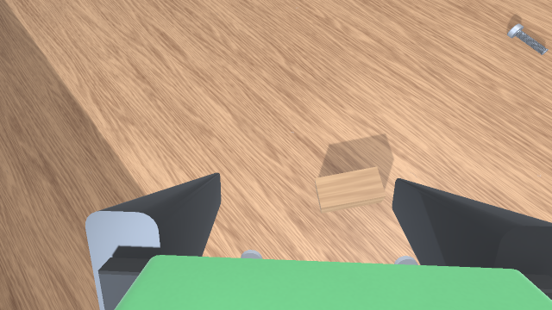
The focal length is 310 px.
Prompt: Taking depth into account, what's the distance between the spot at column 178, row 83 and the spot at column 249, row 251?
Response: approximately 0.376 m

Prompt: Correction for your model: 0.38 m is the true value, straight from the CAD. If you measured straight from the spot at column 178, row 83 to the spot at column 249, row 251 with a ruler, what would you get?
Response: 0.38 m

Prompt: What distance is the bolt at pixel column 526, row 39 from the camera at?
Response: approximately 0.35 m

